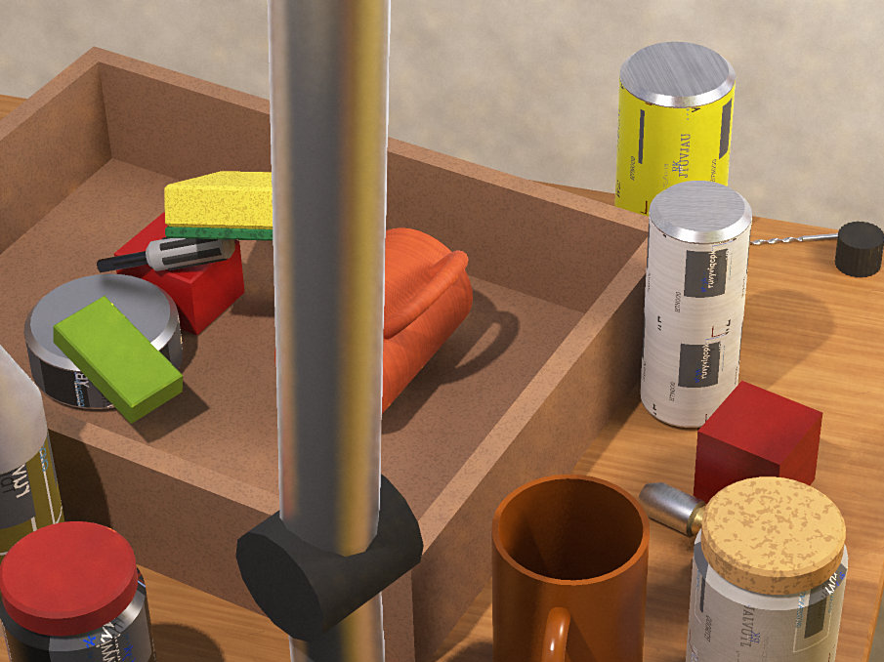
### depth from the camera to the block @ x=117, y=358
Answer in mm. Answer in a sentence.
The range from the camera to the block @ x=117, y=358 is 1181 millimeters.

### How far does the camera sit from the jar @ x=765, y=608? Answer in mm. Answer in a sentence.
The camera sees the jar @ x=765, y=608 at a depth of 981 millimeters.

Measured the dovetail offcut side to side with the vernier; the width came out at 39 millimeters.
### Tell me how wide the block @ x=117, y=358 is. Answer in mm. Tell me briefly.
The block @ x=117, y=358 has a width of 37 millimeters.

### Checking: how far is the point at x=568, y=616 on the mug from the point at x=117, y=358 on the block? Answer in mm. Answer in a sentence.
In the real scene, the point at x=568, y=616 on the mug and the point at x=117, y=358 on the block are separated by 324 millimeters, point to point.

